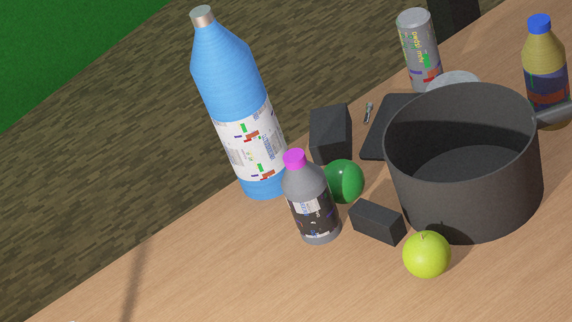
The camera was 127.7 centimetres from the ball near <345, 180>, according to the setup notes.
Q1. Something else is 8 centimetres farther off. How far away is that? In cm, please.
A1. 135.7

